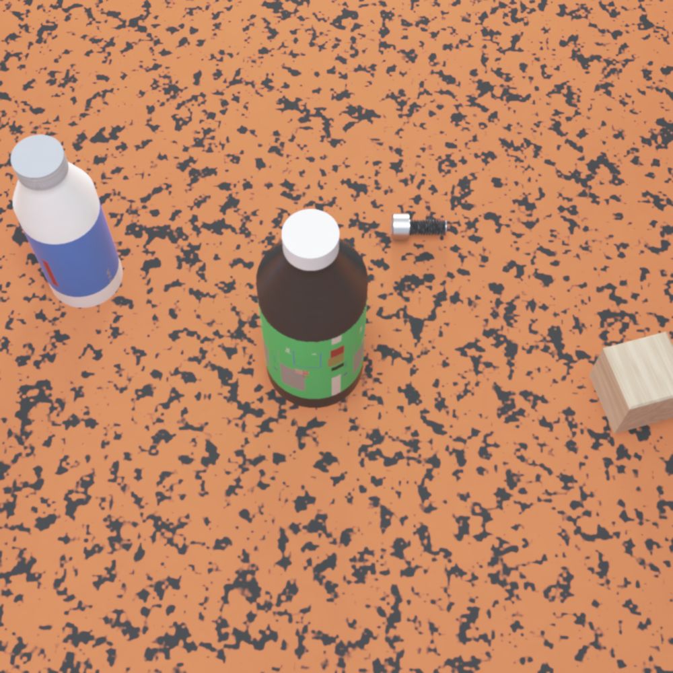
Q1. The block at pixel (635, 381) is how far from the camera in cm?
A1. The camera is 66 cm from the block at pixel (635, 381).

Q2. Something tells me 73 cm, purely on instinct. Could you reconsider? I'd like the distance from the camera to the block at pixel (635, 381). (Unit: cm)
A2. I'd say 66 cm.

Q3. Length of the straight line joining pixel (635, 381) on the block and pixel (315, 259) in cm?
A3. 23 cm or so.

